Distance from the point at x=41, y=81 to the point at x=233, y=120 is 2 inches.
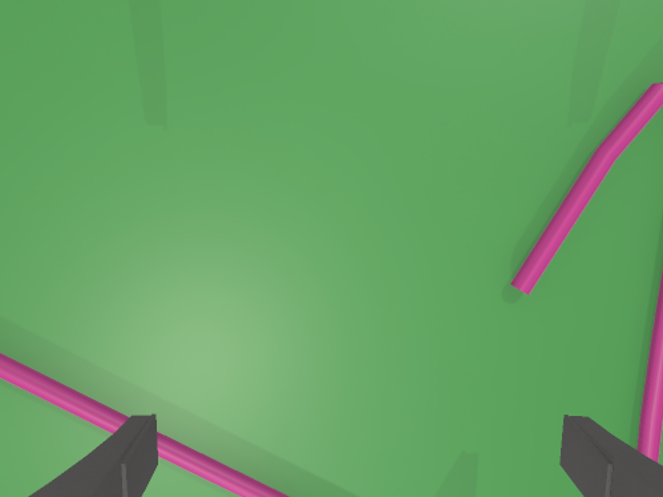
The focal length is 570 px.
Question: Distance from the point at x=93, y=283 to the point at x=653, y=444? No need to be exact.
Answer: 7 inches

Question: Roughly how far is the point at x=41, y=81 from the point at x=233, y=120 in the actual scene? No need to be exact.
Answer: 2 inches

